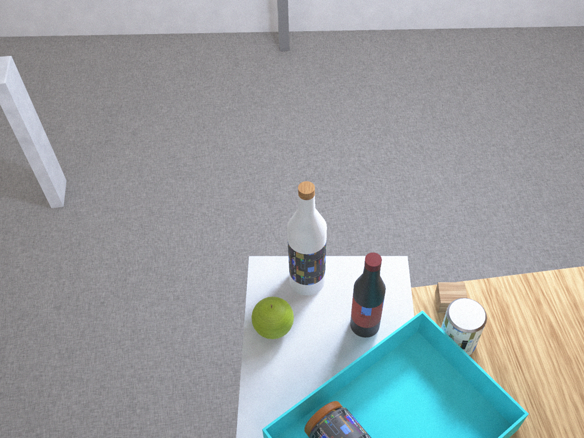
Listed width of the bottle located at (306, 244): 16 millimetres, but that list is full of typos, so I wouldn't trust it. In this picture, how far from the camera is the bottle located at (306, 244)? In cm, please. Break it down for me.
Physical span ≈ 7.3 cm
Opposite edges: (287, 238), (326, 238)
Span in the image = 326 - 287 = 39 px
Focal length ≈ 650 px
Distance from the camera = focal length × physical span / span in the image = 650 × 7.3 / 39 = 121.7 cm
